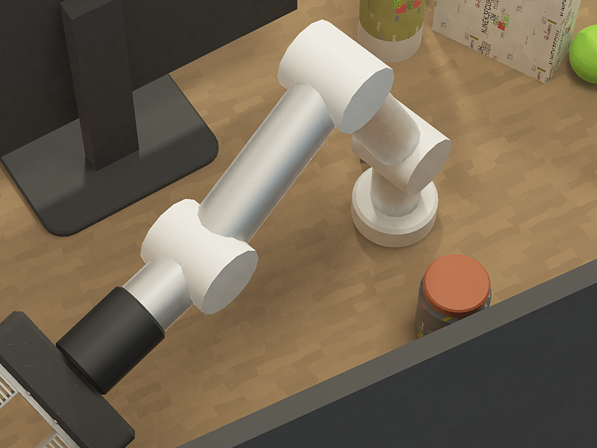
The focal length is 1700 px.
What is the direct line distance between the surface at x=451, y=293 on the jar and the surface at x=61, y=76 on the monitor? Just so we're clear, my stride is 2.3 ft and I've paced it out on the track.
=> around 1.5 ft
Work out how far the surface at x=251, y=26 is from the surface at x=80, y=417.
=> around 2 ft
